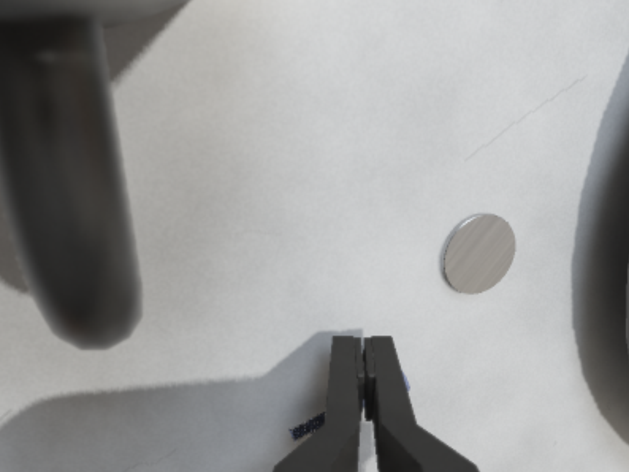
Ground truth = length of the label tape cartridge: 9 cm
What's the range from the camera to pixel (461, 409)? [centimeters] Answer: 16.7 centimeters.
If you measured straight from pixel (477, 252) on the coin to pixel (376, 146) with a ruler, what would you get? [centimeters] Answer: 4.1 centimeters.
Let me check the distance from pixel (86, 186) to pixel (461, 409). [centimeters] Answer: 14.7 centimeters.
